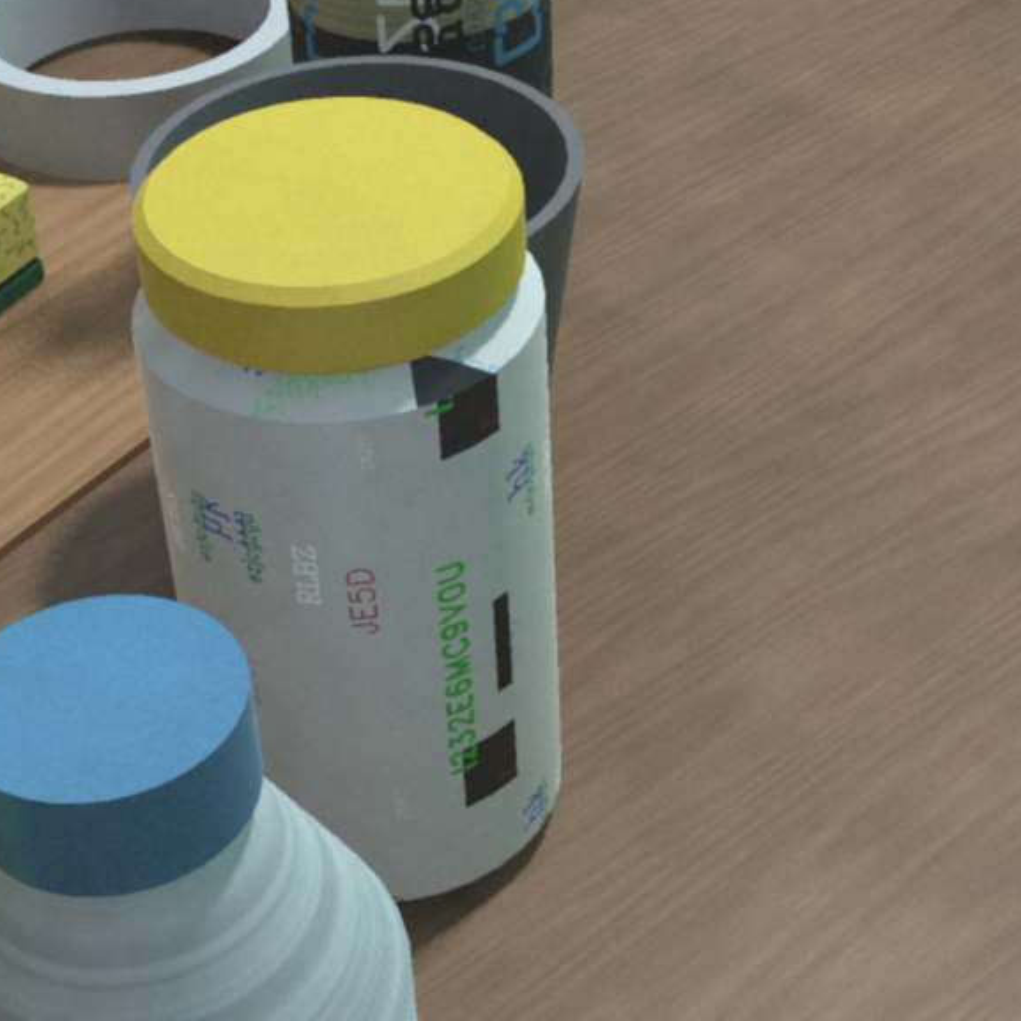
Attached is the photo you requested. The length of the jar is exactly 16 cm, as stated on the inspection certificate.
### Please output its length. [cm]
16 cm end to end.

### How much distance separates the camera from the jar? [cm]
The depth is 40.1 cm.

